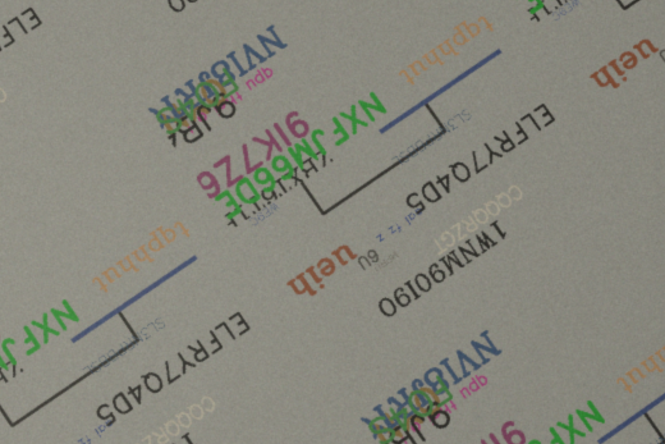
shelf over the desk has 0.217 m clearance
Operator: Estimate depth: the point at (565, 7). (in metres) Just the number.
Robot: 0.311
